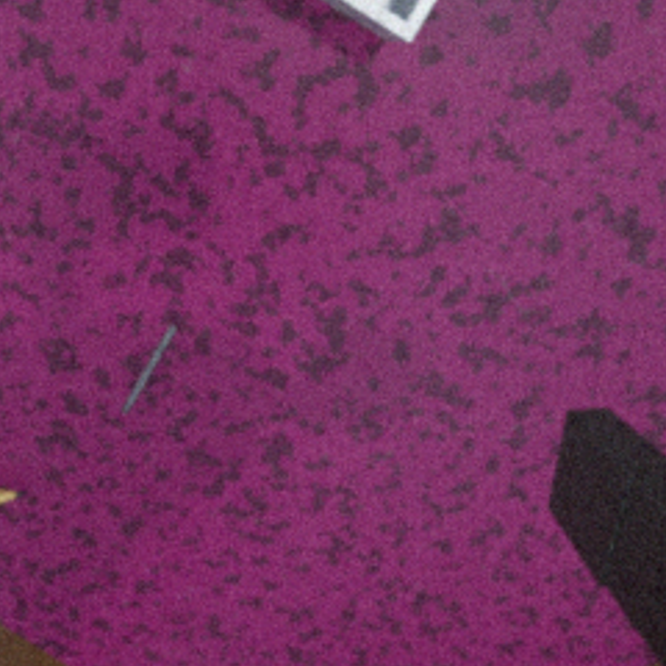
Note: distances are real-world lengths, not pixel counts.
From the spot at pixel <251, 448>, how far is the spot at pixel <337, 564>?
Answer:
6.5 cm
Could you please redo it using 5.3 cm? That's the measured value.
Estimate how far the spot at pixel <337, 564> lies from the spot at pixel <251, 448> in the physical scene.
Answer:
5.3 cm
